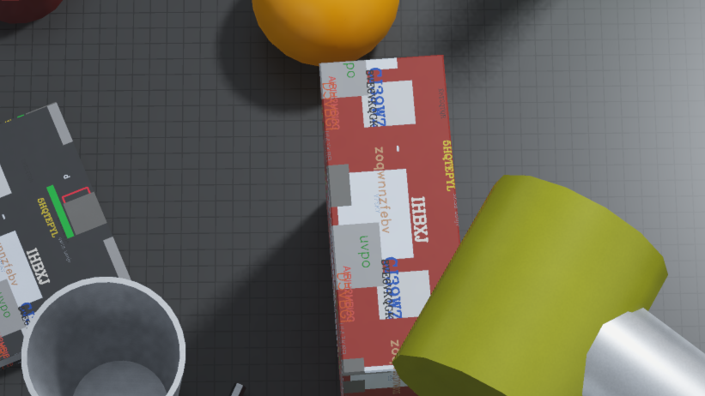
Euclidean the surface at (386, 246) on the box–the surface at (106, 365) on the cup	25.5 cm
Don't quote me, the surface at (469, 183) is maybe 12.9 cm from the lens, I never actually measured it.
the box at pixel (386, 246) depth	145.9 cm
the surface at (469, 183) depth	168.9 cm
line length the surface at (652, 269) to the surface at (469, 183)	56.4 cm
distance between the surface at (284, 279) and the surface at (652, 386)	58.2 cm
